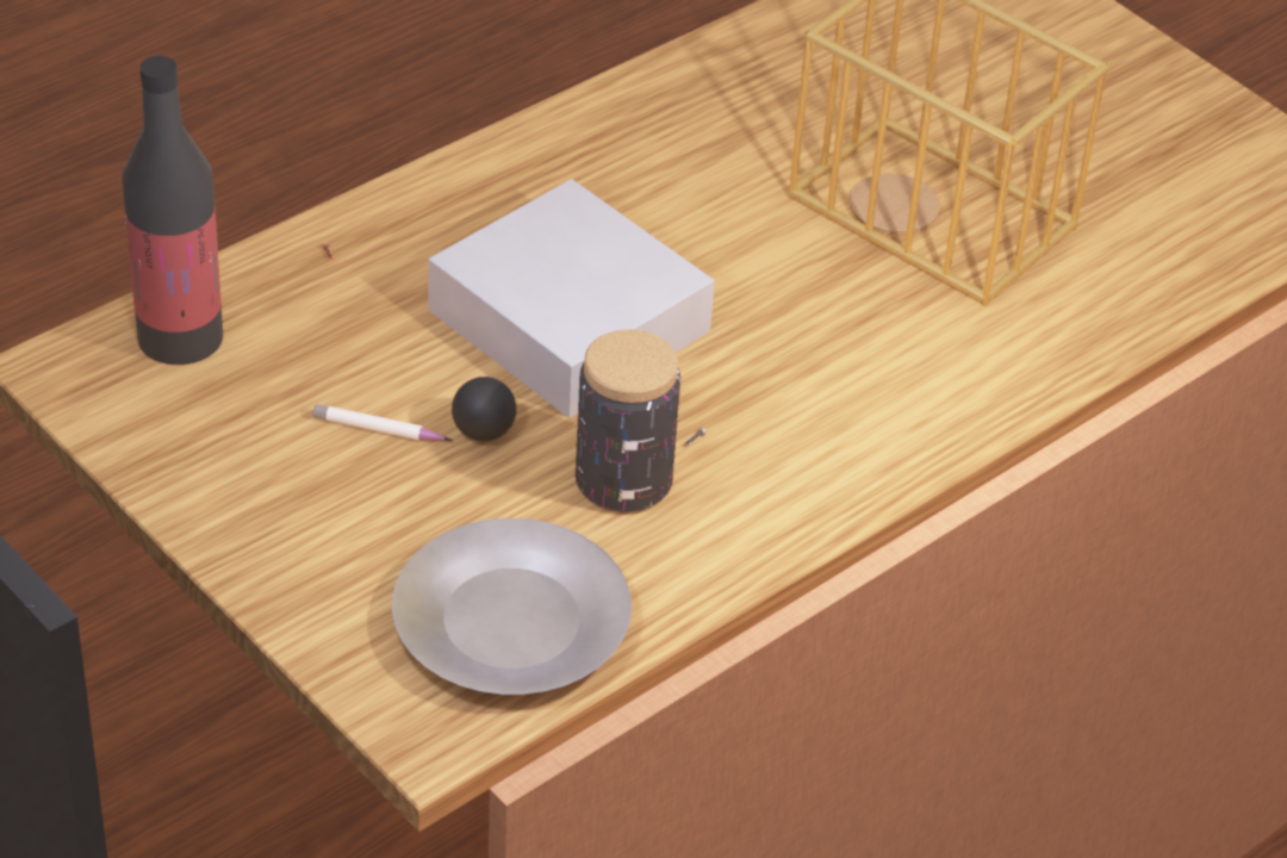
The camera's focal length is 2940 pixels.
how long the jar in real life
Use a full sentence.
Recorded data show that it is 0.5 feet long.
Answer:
Along its longest axis, the jar measures 0.5 feet.
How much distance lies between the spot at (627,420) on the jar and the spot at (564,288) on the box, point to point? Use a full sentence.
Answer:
The straight-line distance between the spot at (627,420) on the jar and the spot at (564,288) on the box is 0.7 feet.
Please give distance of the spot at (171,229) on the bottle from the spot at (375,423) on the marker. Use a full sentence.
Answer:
As the crow flies, the spot at (171,229) on the bottle to the spot at (375,423) on the marker is 0.8 feet.
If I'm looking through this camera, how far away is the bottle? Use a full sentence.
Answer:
The distance from the camera to the bottle is 7.9 feet.
